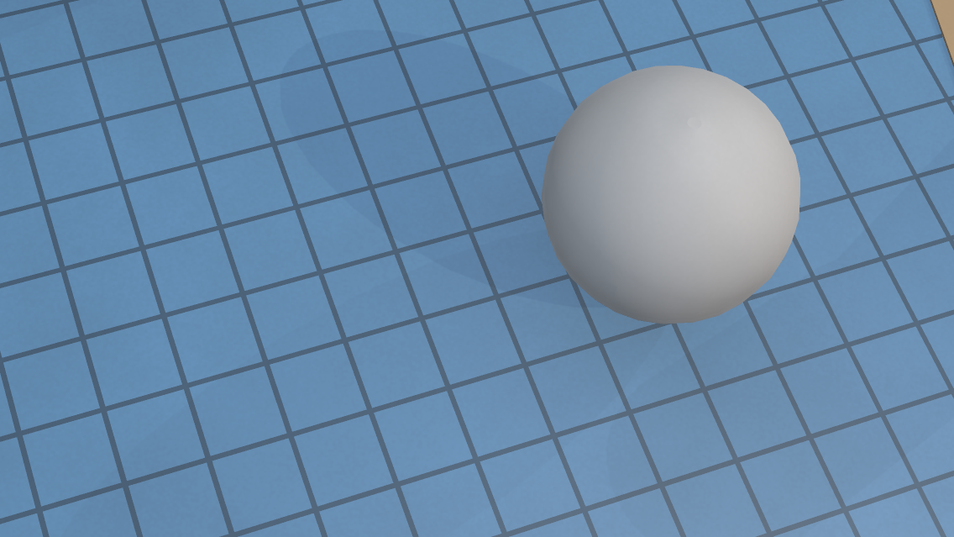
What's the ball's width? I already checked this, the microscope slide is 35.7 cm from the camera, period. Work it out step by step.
Depth ≈ 28.4 cm
Endpoints: (542, 194), (799, 194)
Size in the image = 799 - 542 = 257 px
Focal length ≈ 1670 px
Physical size = depth * size in the image / focal length = 28.4 * 257 / 1670 = 4.4 cm
